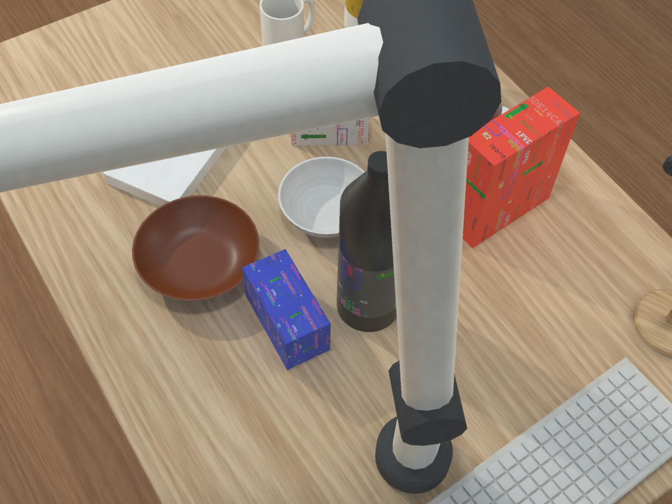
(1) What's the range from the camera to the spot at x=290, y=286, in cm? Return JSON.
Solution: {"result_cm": 114.2}
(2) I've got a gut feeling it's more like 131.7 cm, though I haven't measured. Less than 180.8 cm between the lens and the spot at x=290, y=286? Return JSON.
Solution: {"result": true}
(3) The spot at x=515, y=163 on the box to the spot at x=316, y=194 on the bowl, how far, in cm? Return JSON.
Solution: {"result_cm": 31.3}
